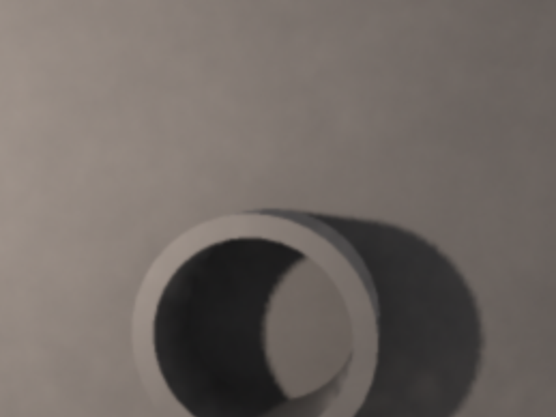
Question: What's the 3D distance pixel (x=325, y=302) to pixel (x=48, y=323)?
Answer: Straight line: 131 mm.

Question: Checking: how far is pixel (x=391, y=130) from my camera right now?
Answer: 296 mm or so.

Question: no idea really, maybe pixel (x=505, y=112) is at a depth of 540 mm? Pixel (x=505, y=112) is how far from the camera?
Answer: It's 289 mm away.

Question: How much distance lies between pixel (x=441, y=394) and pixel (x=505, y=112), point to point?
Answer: I'd say 119 mm.

